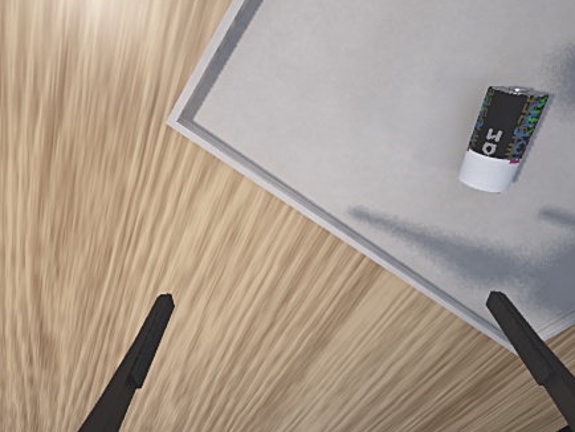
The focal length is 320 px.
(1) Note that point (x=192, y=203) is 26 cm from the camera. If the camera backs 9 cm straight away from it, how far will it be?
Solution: 35 cm
